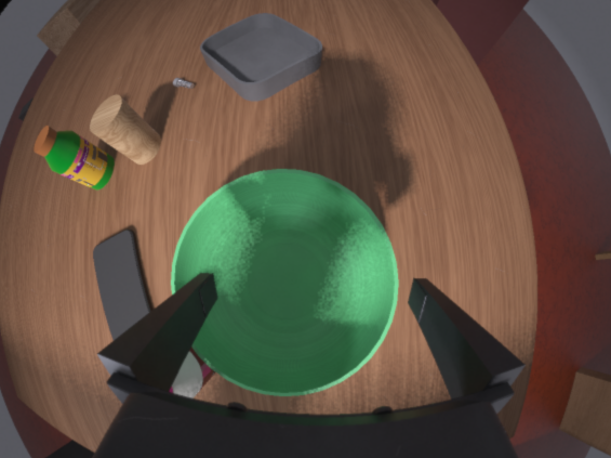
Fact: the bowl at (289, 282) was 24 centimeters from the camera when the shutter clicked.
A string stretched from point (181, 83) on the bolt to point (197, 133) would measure 10 centimeters.
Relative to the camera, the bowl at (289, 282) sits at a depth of 24 centimeters.
